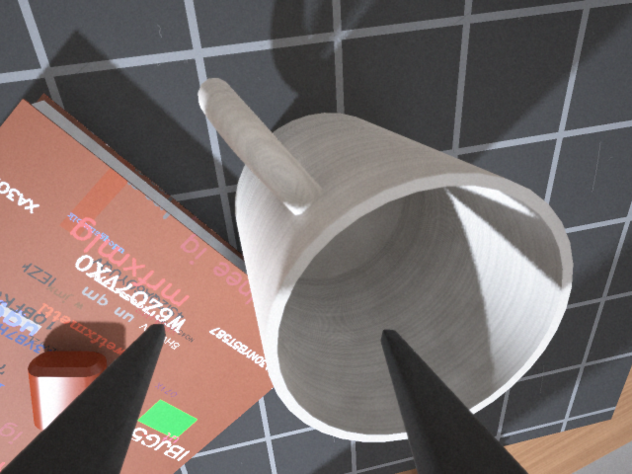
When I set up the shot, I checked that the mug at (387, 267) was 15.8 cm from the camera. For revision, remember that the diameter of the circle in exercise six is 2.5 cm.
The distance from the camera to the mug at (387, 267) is 15.8 cm.
